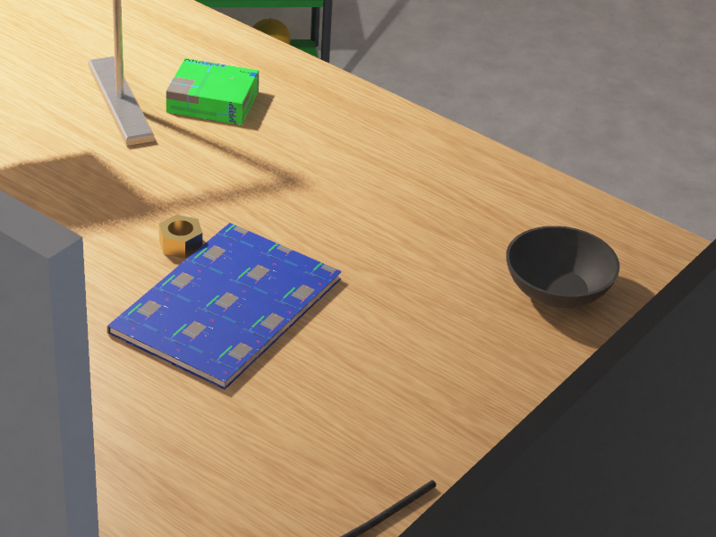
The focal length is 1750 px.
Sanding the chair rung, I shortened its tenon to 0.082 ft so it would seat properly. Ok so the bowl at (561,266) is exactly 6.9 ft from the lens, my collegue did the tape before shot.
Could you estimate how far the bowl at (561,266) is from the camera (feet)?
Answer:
6.9 ft
